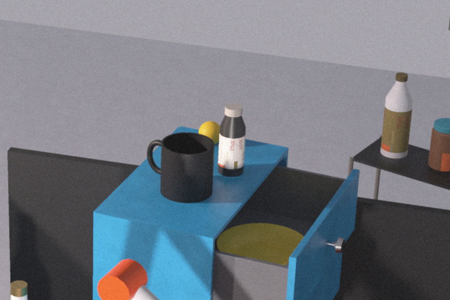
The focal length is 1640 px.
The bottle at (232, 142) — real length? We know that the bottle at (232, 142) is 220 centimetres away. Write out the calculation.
Depth = 220.0 cm (from the question)
Endpoints: (230, 176), (234, 103)
Size in the image = √((234 − 230)² + (176 − 103)²) = 73 px
Physical size = depth × size in the image / focal length = 220.0 × 73 / 1640 = 9.8 cm
